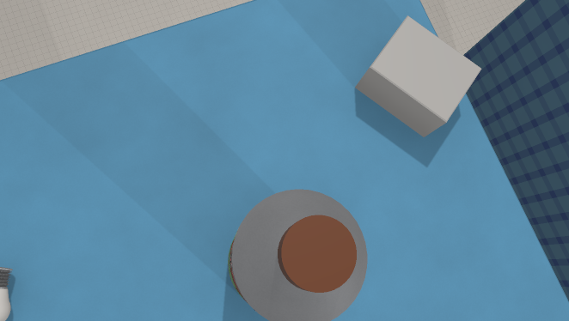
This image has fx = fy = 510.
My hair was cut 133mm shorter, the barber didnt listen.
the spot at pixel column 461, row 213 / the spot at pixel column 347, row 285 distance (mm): 174
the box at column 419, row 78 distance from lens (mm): 342
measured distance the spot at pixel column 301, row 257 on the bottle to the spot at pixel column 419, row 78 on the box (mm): 192
